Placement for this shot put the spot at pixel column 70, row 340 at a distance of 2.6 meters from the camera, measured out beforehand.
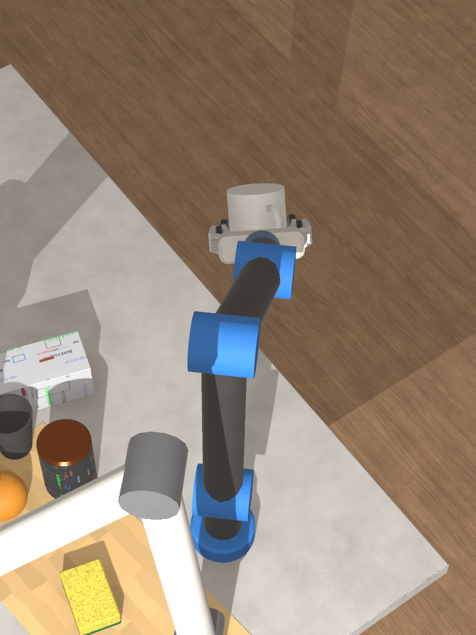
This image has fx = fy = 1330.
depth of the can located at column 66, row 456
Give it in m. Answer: The camera is 2.38 meters from the can located at column 66, row 456.
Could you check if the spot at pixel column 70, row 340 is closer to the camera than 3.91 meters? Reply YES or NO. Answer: YES
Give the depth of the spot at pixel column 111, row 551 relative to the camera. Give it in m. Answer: It's 2.44 meters away.
